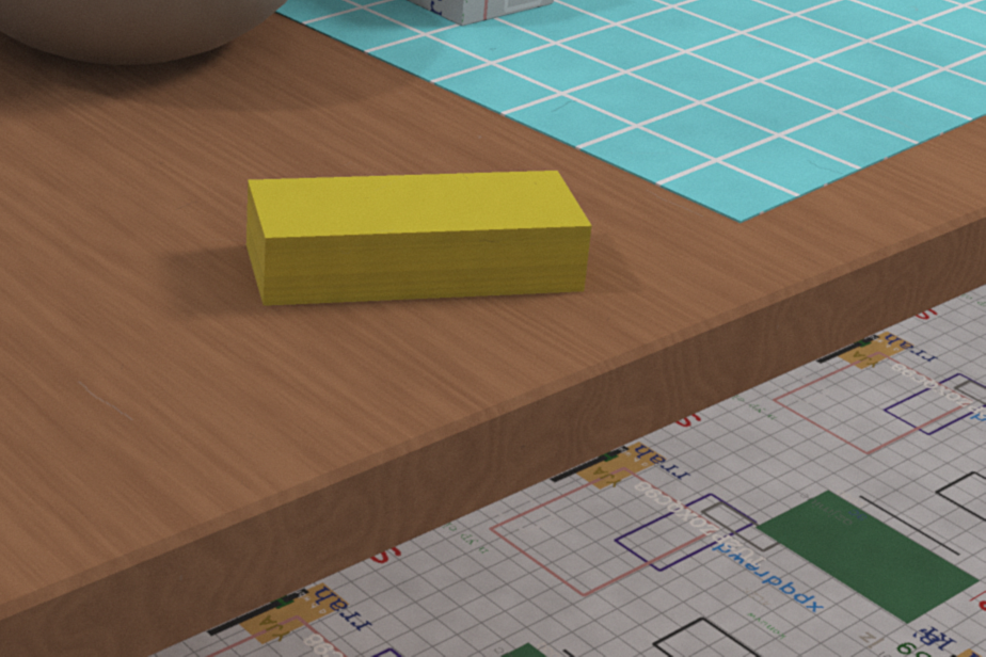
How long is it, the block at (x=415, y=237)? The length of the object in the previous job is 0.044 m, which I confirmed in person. The true length of the block at (x=415, y=237), not its pixel size, is 0.09 m.
